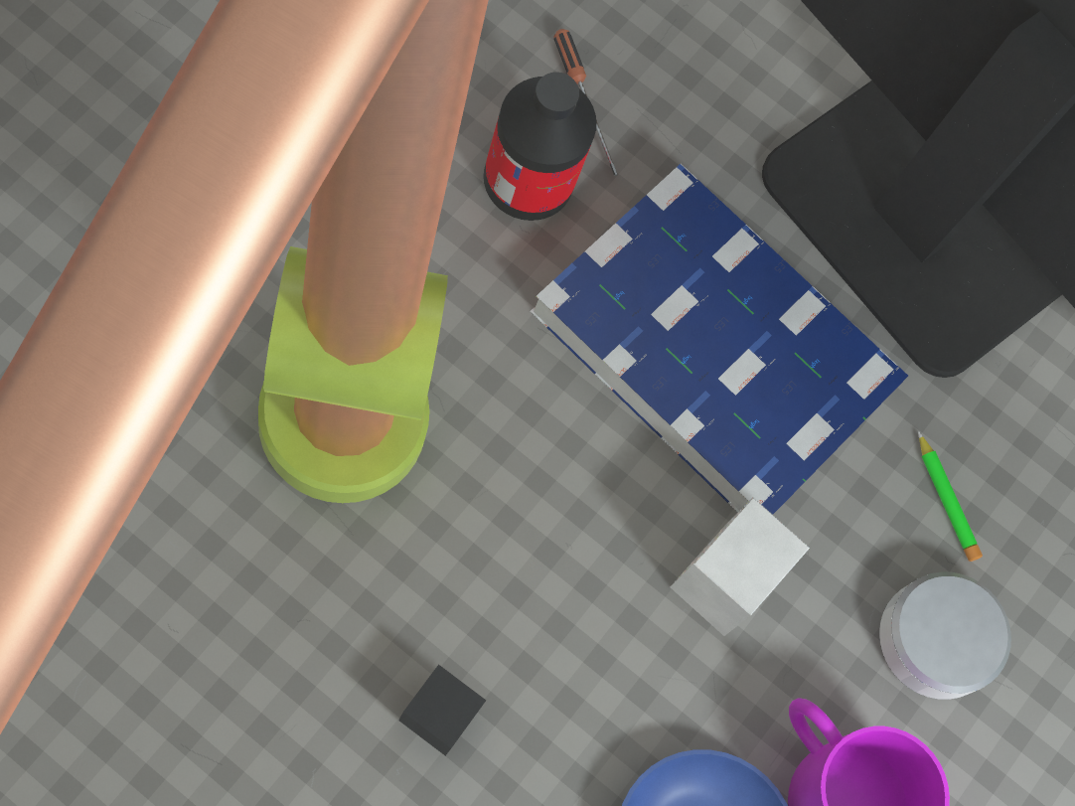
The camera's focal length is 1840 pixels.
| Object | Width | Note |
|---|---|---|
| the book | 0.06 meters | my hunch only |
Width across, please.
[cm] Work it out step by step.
Distance from the camera: about 133.4 cm
Opposite edges: (642, 418), (790, 266)
Size in the image = sqrt((790 - 642)^2 + (418 - 266)^2) = 212 px
Physical size = distance from the camera * size in the image / focal length = 133.4 * 212 / 1840 = 15.4 cm
